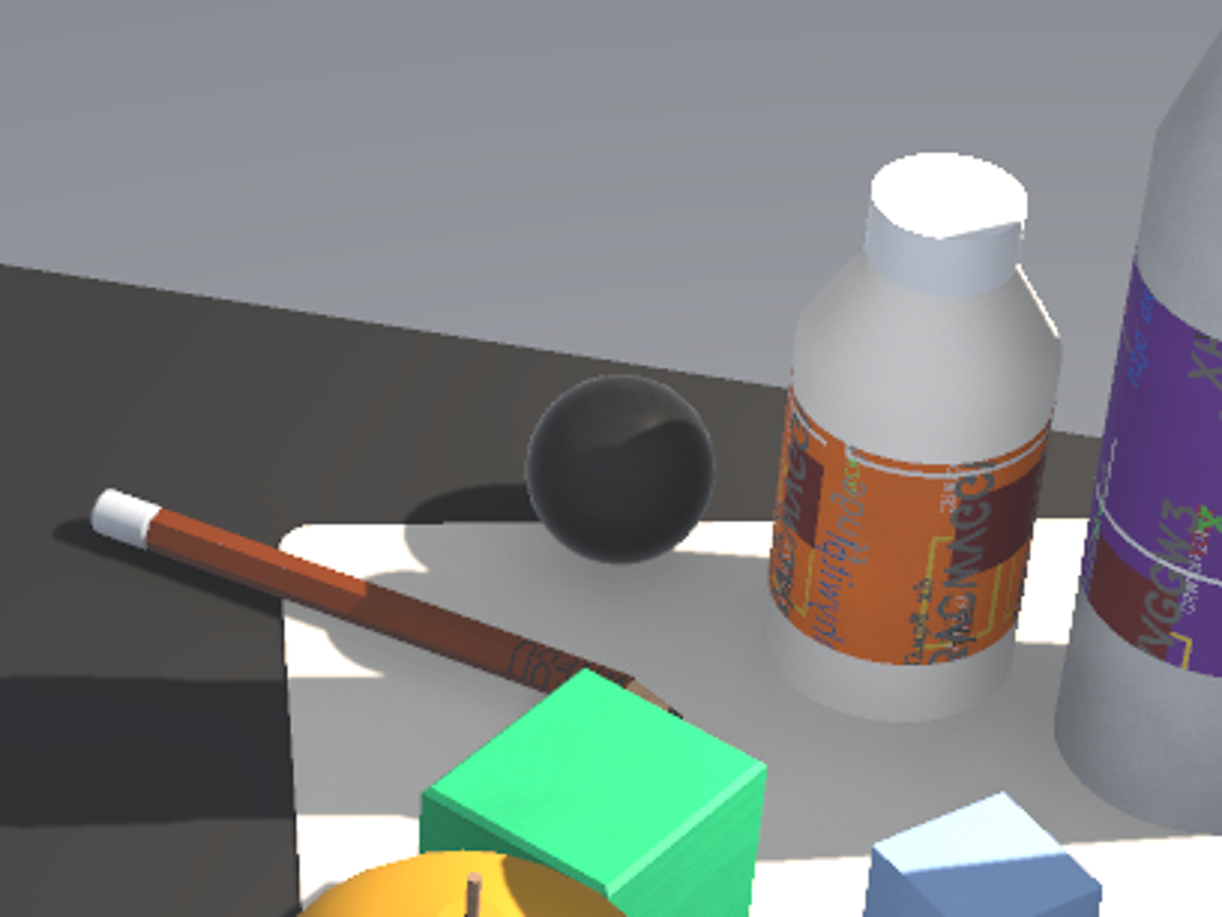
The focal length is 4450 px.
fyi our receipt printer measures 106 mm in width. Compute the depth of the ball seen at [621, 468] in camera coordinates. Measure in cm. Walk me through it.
True size ≈ 3.9 cm
Endpoints: (528, 468), (714, 468)
Size in the image = 714 - 528 = 186 px
Distance = focal length * true size / size in the image = 4450 * 3.9 / 186 = 93.3 cm
